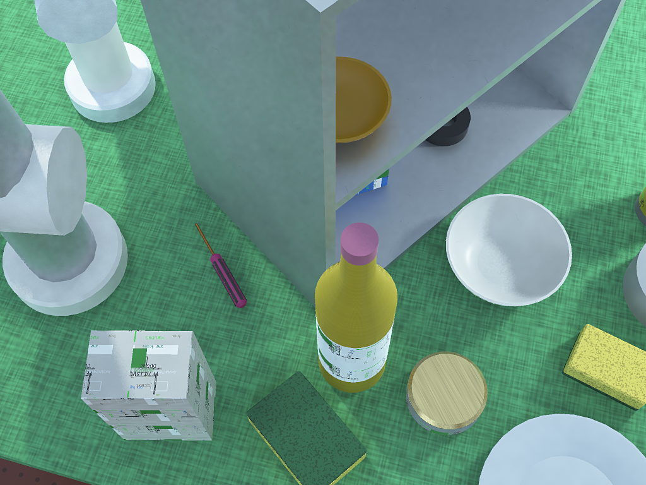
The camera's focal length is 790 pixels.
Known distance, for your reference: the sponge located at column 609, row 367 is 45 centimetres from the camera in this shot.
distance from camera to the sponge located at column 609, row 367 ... 45 centimetres
